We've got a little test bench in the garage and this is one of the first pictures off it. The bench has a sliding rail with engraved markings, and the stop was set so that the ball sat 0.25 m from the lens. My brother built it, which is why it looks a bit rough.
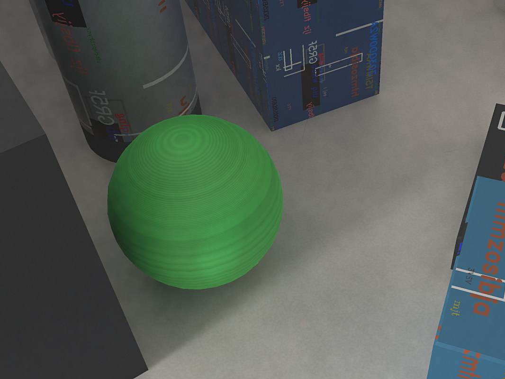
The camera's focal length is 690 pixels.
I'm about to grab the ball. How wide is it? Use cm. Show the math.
Distance ≈ 25.0 cm (from the question)
Edge pixels: (133, 264), (256, 140)
Apparent size = √((256 - 133)² + (264 - 140)²) = 175 px
Actual size = distance · apparent size / focal length = 25.0 · 175 / 690 = 6.3 cm
